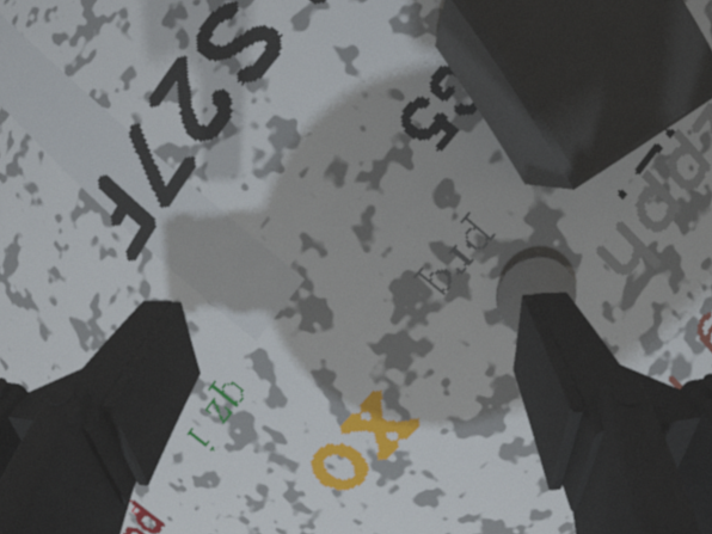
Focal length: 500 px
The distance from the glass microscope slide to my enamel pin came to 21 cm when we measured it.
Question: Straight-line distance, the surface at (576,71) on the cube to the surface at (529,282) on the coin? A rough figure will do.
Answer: The surface at (576,71) on the cube and the surface at (529,282) on the coin are 6 cm apart.

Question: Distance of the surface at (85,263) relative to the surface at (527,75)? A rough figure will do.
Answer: The vector from the surface at (527,75) to the surface at (85,263) has a length of 13 cm.

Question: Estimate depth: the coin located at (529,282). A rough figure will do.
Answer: The coin located at (529,282) is at a depth of 12 cm.

